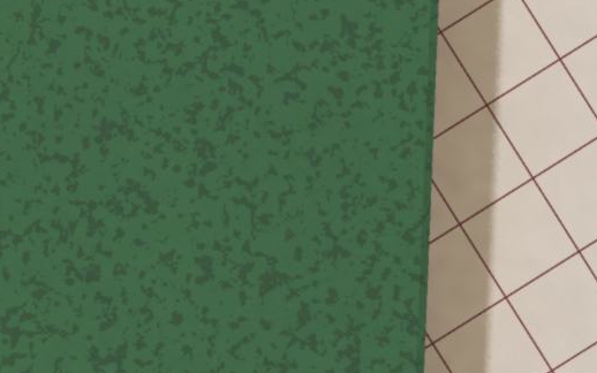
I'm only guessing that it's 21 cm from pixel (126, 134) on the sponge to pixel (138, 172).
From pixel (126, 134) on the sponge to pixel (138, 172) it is 0.5 cm.
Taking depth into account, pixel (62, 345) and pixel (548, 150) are 7.6 cm apart.
